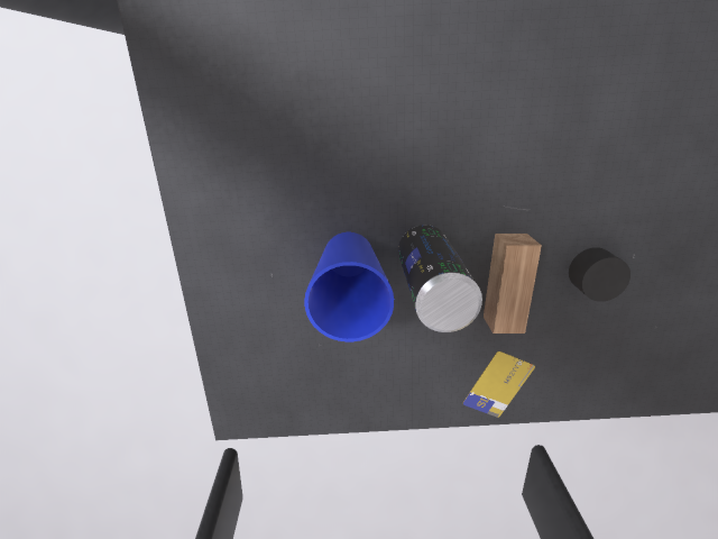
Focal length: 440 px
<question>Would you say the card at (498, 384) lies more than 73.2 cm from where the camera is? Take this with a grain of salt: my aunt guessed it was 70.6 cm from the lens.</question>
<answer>no</answer>
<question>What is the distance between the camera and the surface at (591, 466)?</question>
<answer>Roughly 168.1 cm from the viewpoint.</answer>
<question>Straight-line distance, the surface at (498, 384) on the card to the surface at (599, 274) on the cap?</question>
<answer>Estimated: 17.9 cm.</answer>
